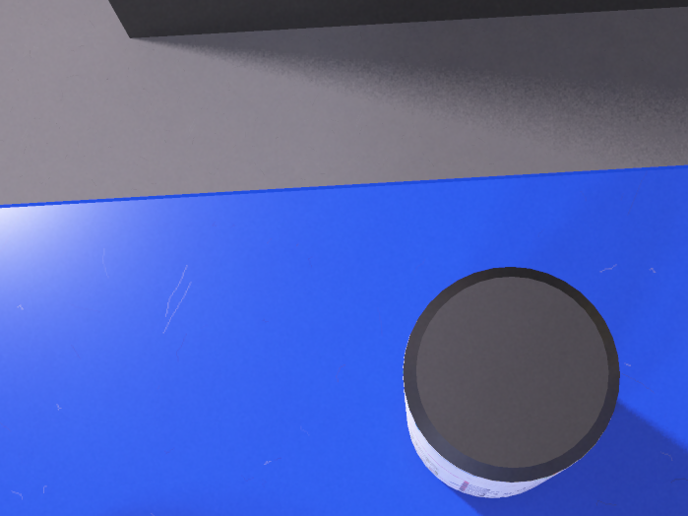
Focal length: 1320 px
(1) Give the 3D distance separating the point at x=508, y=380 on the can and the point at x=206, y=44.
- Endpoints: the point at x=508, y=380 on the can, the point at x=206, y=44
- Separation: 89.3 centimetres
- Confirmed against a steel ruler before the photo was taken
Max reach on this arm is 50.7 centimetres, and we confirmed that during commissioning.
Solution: The stated value is 89.3 centimetres.
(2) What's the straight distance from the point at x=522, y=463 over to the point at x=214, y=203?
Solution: I get 20.1 centimetres.
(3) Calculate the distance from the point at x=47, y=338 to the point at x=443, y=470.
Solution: It comes to 17.8 centimetres.
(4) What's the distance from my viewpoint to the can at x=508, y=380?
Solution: It's 39.4 centimetres away.
